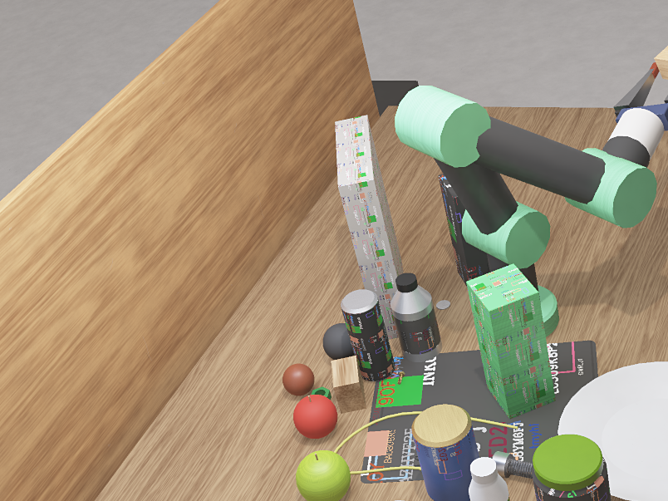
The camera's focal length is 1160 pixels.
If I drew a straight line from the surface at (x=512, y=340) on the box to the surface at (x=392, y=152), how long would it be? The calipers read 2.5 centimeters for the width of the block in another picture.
80 centimeters
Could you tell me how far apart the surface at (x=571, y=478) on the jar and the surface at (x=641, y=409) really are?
27 centimeters
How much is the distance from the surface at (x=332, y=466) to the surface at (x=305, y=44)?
92 centimeters
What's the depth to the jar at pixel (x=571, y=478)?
128 centimeters
